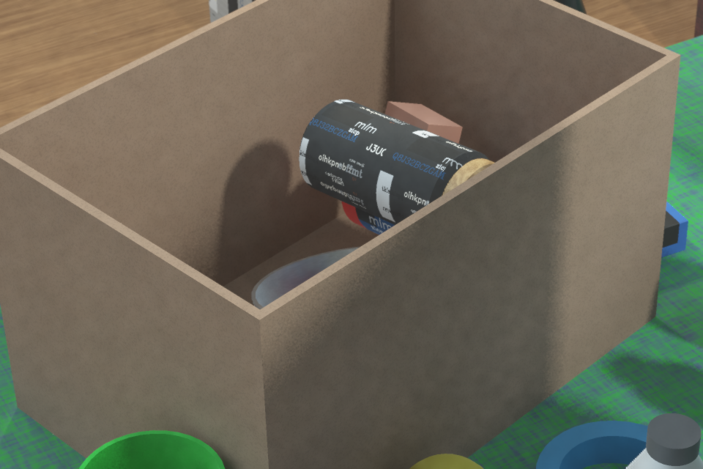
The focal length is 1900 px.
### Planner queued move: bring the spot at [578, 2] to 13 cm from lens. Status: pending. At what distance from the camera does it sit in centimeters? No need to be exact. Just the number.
152

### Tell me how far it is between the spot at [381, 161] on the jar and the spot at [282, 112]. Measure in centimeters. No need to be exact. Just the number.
15

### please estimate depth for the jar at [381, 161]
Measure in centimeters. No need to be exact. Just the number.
125

